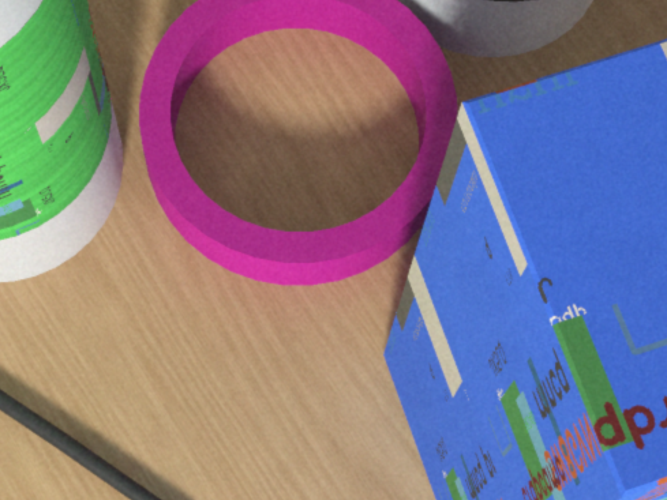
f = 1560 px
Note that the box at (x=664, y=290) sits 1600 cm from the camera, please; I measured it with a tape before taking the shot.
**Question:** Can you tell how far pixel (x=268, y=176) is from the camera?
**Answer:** 48.1 cm.

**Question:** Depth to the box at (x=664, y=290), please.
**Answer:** It looks closer to 26.9 cm, so I'd double-check that 1600 cm.

